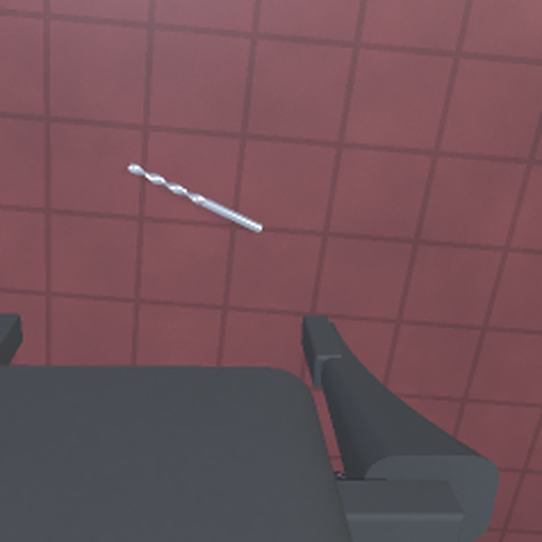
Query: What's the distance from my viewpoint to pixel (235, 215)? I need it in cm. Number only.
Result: 19.1
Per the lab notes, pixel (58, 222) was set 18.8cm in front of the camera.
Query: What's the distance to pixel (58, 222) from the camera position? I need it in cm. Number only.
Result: 18.8
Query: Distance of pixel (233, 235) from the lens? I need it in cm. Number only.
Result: 19.8
